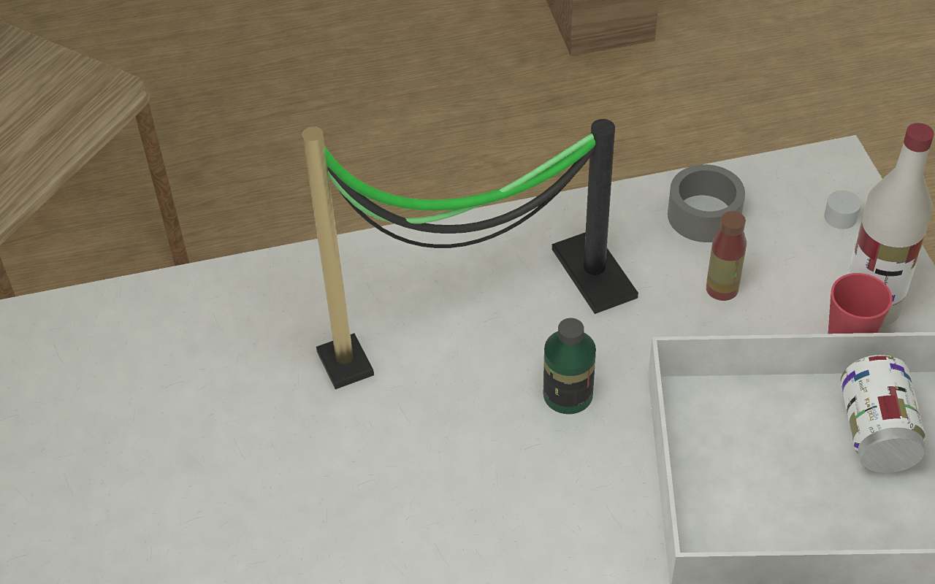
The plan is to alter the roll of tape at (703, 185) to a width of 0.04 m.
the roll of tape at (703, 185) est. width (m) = 0.1
